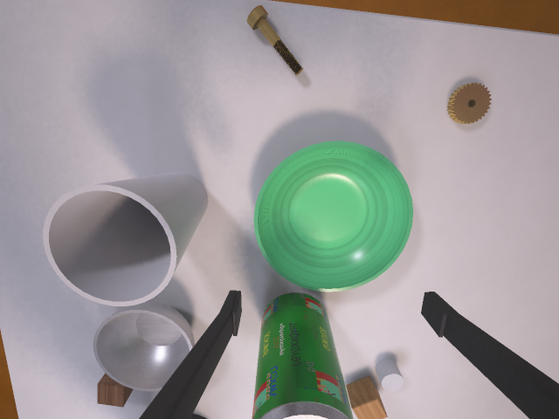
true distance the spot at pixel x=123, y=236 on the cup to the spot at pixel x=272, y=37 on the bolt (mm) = 179
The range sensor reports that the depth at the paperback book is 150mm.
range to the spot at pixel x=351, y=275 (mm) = 247
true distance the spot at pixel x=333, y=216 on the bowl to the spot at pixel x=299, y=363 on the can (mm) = 120
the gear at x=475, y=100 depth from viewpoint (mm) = 221
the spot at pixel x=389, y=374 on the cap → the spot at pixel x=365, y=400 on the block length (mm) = 35
